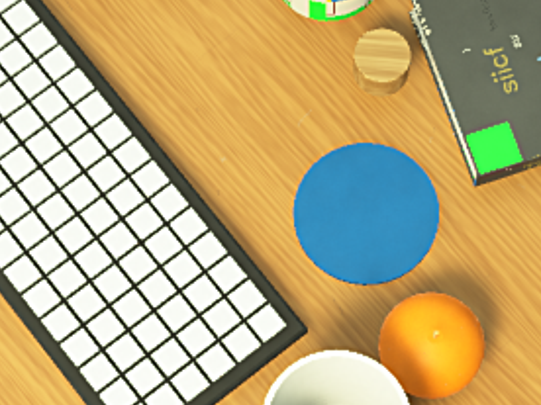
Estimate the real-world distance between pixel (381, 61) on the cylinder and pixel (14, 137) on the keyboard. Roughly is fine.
Around 23 centimetres, point to point.
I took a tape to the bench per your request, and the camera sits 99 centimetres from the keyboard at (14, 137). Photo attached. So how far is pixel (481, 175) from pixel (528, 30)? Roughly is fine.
It comes to 9 centimetres.
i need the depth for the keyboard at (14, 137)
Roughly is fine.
From what you told me, 99 centimetres.
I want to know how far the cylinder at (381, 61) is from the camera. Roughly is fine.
Depth: 98 centimetres.
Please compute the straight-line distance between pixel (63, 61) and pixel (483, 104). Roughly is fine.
It comes to 24 centimetres.
